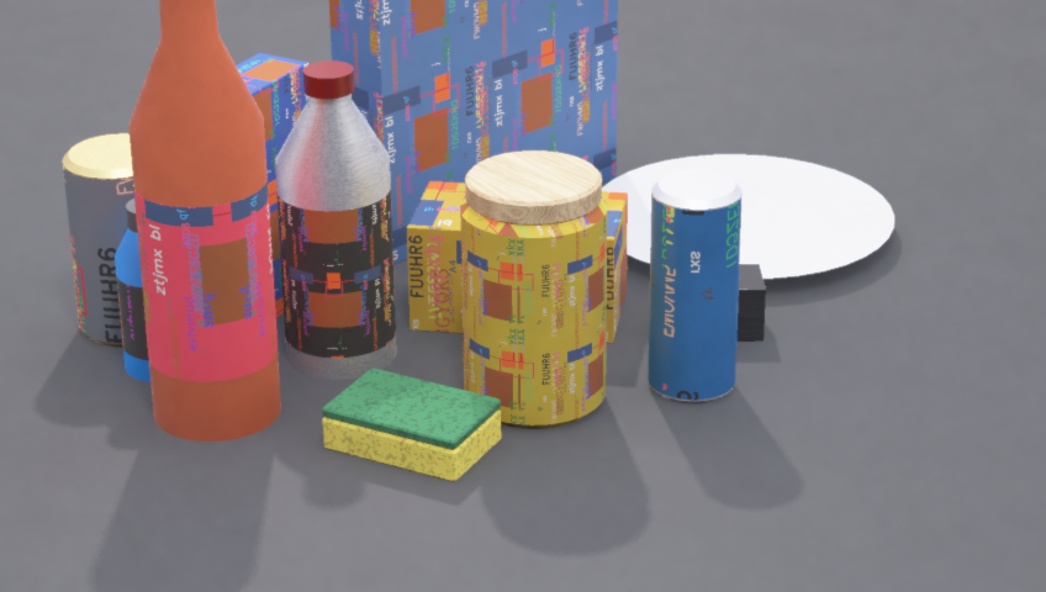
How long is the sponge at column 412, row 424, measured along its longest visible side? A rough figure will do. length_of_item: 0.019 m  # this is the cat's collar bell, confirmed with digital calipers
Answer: About 0.1 m.
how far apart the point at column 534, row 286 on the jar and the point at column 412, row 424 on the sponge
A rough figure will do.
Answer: About 0.1 m.
